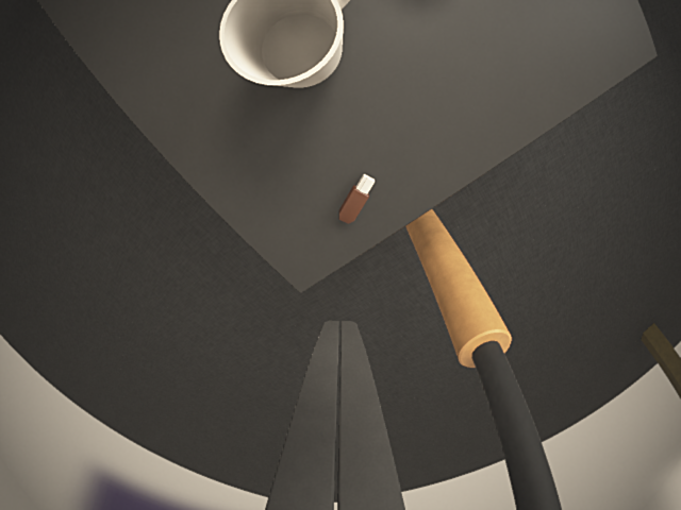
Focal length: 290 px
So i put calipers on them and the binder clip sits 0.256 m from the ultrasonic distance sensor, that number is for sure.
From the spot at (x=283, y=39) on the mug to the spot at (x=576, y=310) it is 1.825 m.
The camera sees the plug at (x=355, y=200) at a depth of 0.271 m.
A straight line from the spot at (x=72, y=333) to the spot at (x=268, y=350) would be 1.592 m long.
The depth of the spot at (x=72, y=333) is 1.399 m.
